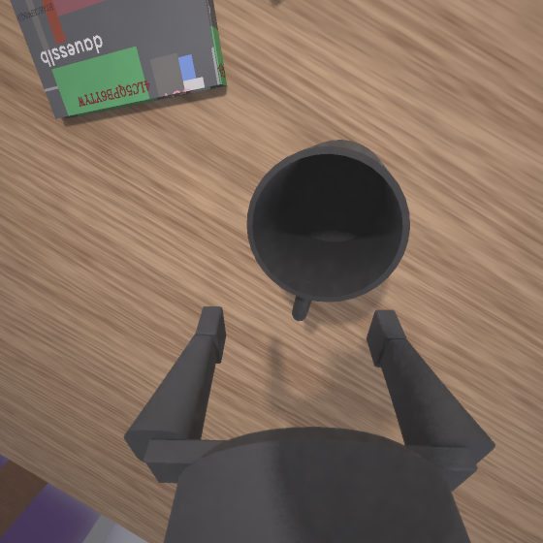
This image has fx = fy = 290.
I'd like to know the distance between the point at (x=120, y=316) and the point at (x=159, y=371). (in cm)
Roughly 8.4 centimetres.
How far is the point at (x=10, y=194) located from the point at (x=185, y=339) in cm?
Roughly 23.3 centimetres.
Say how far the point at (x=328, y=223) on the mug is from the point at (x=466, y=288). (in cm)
Roughly 11.6 centimetres.
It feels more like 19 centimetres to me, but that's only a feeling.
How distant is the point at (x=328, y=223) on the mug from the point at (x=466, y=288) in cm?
Roughly 11.6 centimetres.
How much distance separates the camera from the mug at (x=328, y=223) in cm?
Roughly 22.1 centimetres.
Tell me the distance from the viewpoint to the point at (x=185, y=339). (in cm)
Roughly 32.2 centimetres.
